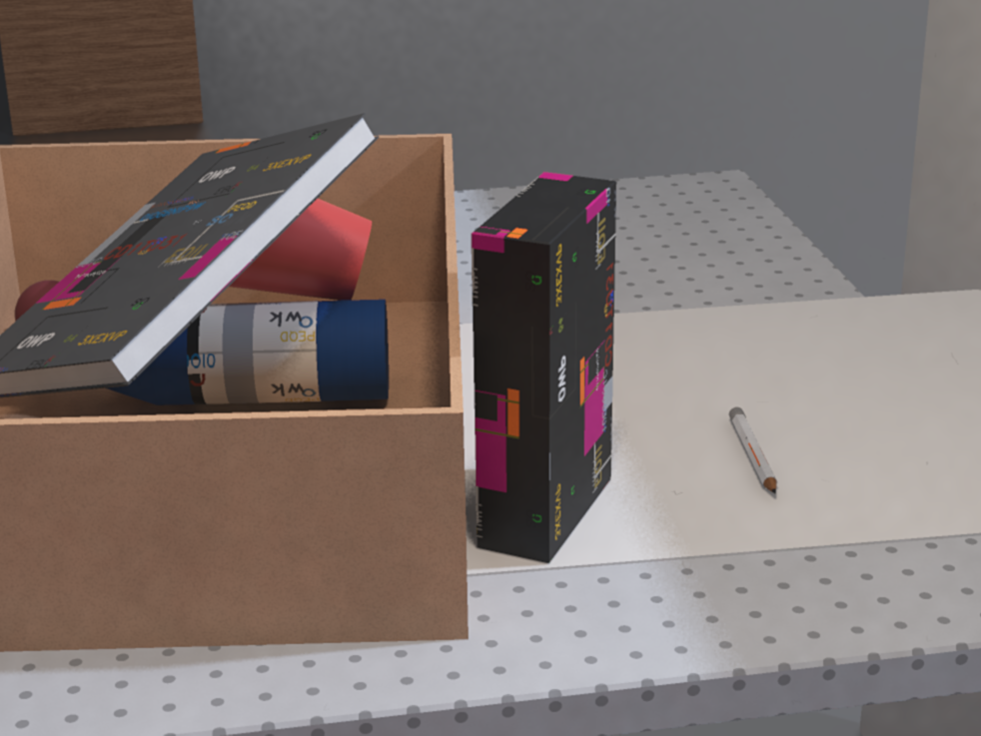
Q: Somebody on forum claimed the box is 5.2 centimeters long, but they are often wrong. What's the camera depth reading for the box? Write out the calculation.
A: Physical span ≈ 19.6 cm
Opposite edges: (537, 560), (544, 172)
Span in pixels = √((544 - 537)² + (560 - 172)²) = 388 px
Focal length ≈ 1700 px
Distance from the camera = focal length × physical span / span in pixels = 1700 × 19.6 / 388 = 85.9 cm
